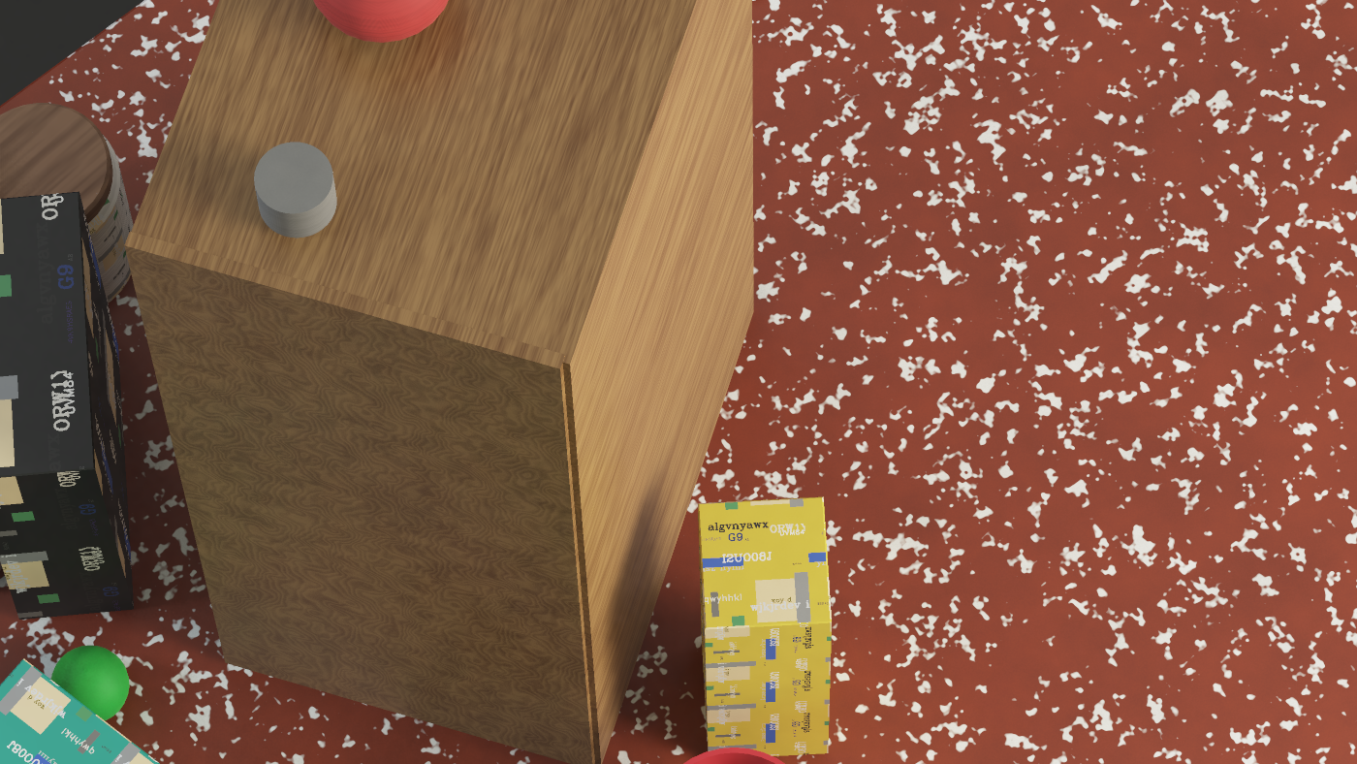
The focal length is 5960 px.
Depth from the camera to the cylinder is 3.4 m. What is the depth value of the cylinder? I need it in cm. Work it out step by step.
Depth = 340.0 cm (as stated)
So the depth is 340.0 cm.
